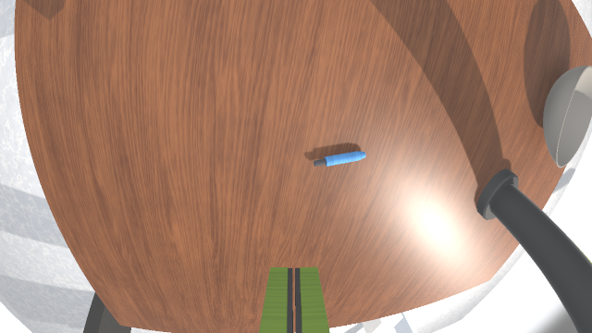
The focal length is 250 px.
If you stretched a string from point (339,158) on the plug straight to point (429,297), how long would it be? Approximately 491 mm.
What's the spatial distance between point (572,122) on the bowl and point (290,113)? Approximately 519 mm.
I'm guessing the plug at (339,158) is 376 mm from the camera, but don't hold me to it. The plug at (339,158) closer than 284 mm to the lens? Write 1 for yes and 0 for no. 1
